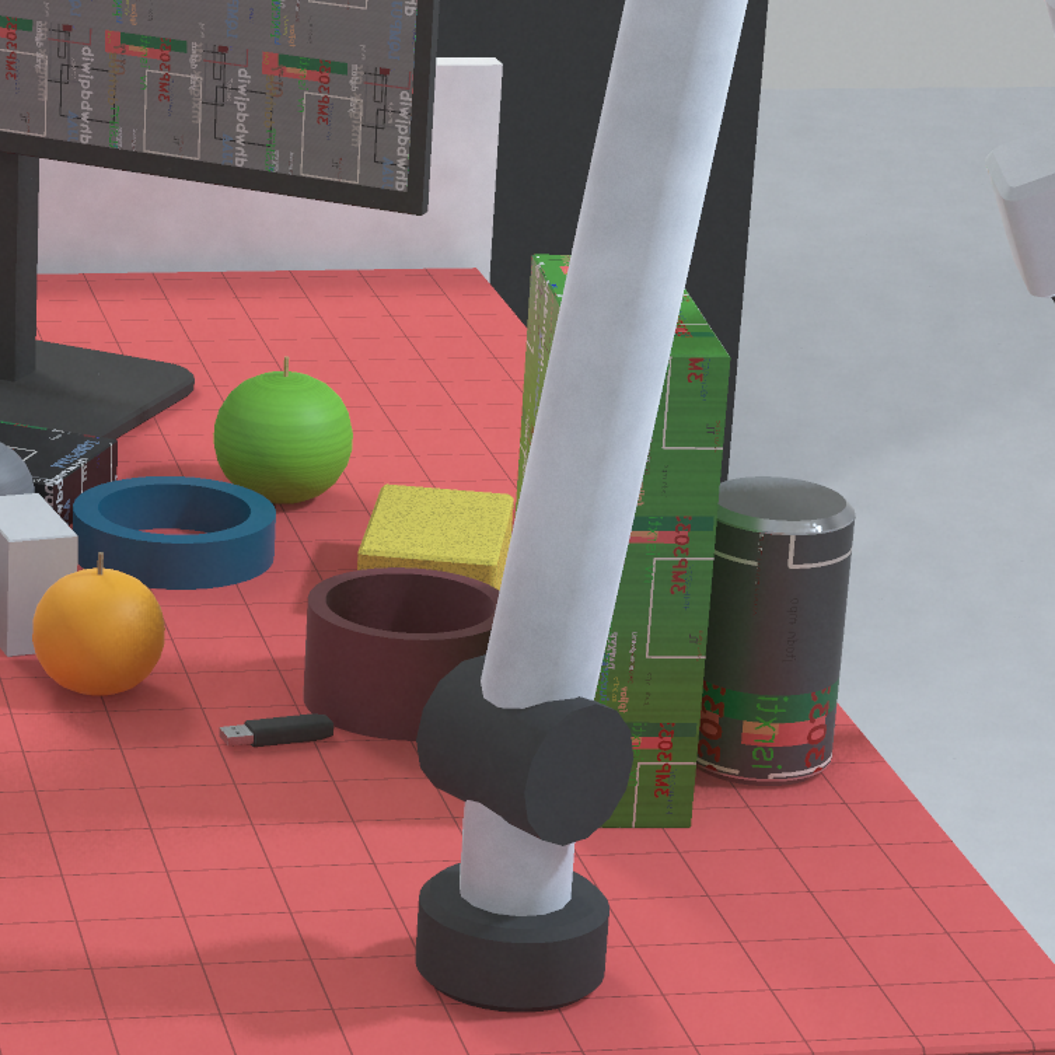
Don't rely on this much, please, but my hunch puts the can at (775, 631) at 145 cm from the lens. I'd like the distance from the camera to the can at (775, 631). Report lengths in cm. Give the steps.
True size ≈ 5.9 cm
Edges: (707, 626), (843, 637)
Apparent size = √((843 − 707)² + (637 − 626)²) = 136 px
Focal length ≈ 3950 px
Distance from the camera = focal length × true size ÷ apparent size = 3950 × 5.9 ÷ 136 = 171.4 cm
